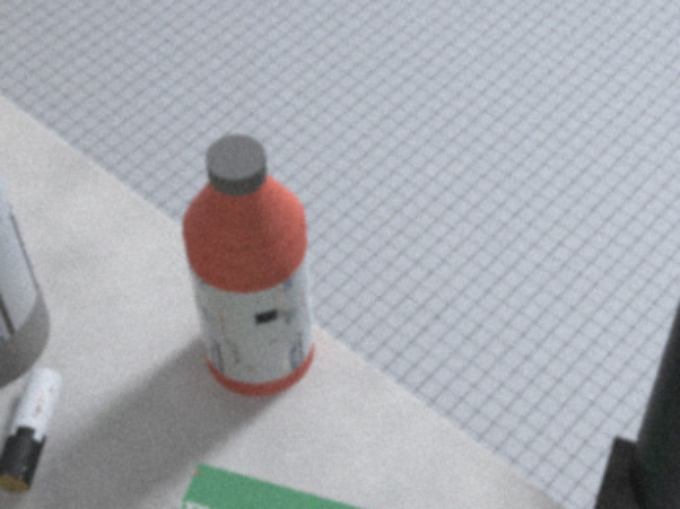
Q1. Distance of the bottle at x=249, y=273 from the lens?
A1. 68 centimetres.

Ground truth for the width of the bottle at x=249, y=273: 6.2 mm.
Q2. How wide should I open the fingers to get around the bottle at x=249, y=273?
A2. 6.2 mm can't be right. It looks like about 6.2 centimetres.

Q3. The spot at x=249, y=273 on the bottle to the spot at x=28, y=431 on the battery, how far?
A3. 16.9 centimetres.

